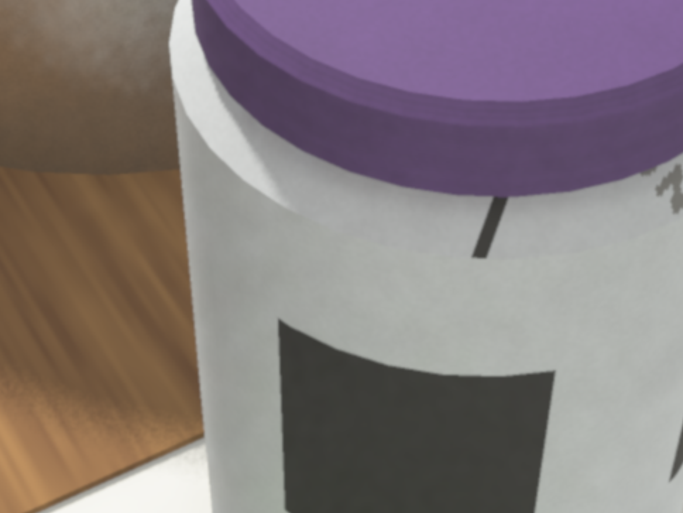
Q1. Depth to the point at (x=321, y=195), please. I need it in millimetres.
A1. 206 mm.

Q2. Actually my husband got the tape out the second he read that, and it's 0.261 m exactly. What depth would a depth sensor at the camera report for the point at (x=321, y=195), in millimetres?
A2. 261 mm.

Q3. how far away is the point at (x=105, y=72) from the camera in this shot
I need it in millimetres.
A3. 446 mm.

